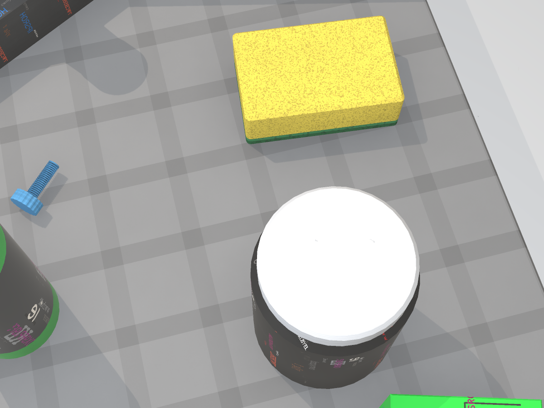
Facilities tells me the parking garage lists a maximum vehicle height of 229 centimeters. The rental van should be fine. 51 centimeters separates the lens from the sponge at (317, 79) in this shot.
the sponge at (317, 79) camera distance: 51 centimeters
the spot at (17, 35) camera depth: 54 centimeters
